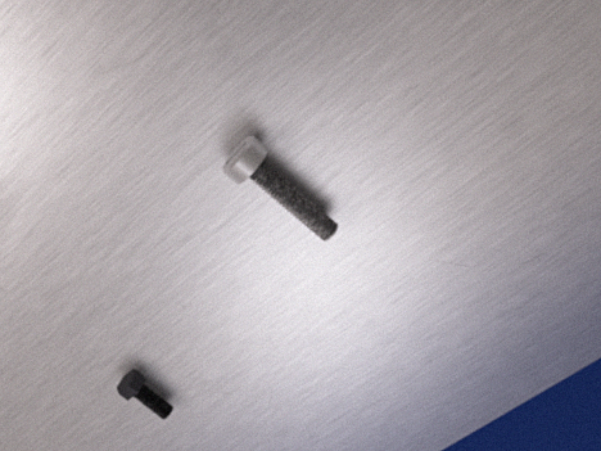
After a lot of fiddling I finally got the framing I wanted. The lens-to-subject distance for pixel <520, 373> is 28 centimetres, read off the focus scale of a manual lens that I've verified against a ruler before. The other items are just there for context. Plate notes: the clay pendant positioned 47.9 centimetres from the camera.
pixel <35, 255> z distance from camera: 24.2 centimetres
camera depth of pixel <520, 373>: 28 centimetres
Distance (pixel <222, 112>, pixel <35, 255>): 9.8 centimetres
